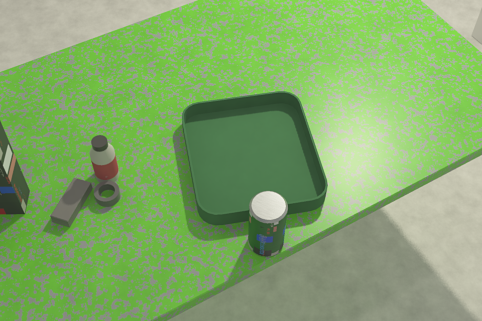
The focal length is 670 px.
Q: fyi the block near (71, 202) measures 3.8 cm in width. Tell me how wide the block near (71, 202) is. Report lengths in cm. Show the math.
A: True span ≈ 3.8 cm (your figure)
No estimate is needed, so the answer is 3.8 cm.
